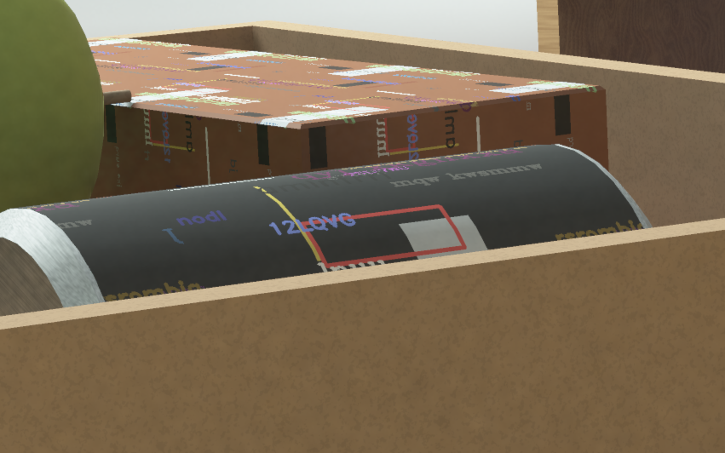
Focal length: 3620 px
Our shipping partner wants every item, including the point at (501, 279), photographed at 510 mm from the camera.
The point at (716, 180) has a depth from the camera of 740 mm.
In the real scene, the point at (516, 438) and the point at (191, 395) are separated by 54 mm, point to point.
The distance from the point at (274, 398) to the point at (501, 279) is 40 mm.
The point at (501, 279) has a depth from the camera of 522 mm.
